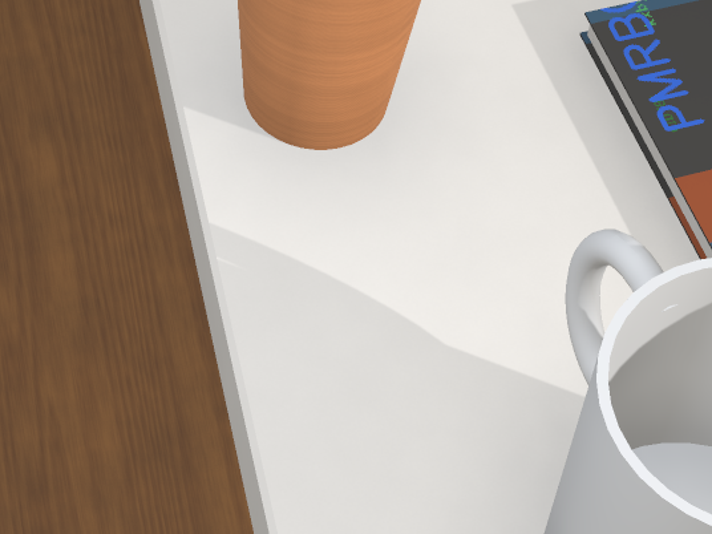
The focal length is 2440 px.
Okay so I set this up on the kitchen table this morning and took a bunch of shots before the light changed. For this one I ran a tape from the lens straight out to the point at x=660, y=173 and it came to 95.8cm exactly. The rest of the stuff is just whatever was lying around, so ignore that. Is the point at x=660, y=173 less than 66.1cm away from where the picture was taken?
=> nope
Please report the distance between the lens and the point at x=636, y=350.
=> 81.2cm
